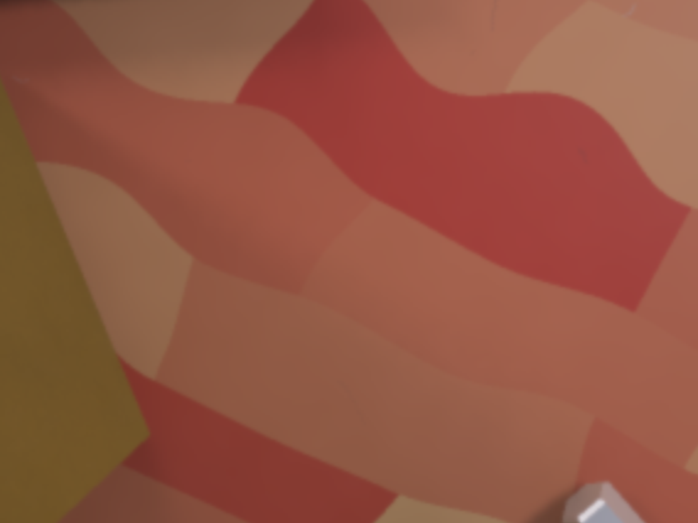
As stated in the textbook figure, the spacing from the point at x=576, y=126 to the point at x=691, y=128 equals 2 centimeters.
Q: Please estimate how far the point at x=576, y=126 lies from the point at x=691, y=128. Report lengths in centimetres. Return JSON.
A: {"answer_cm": 2}
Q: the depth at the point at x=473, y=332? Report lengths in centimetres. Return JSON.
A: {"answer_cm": 14}
